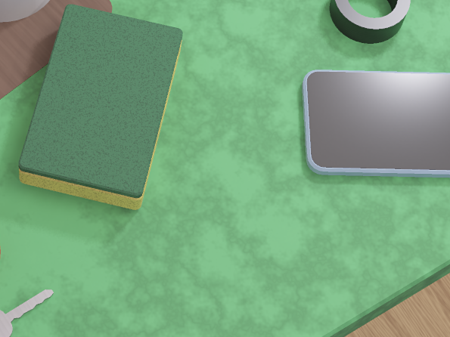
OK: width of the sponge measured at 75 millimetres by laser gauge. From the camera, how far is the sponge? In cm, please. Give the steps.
True size = 7.5 cm, as given
Edge pixels: (40, 90), (162, 121)
Apparent size = √((162 - 40)² + (121 - 90)²) = 126 px
Focal length ≈ 1450 px
Distance = focal length × true size / apparent size = 1450 × 7.5 / 126 = 86.3 cm
